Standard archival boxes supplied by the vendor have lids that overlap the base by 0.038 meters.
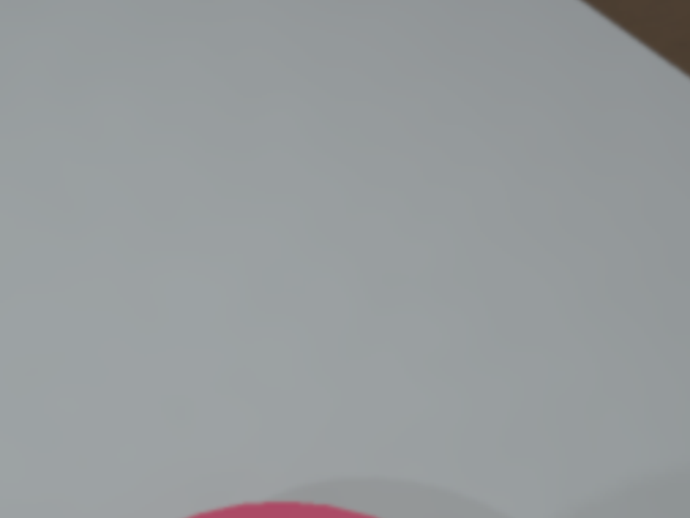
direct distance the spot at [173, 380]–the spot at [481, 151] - 0.154 meters
